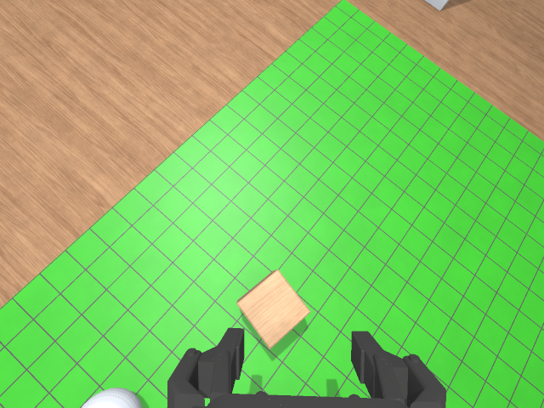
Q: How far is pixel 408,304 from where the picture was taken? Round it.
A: ~13 inches
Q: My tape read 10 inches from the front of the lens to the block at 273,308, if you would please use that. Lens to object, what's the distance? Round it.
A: 10 inches
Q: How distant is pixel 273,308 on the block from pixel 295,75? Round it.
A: ~13 inches
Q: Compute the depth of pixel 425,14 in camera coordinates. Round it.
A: ~55 inches
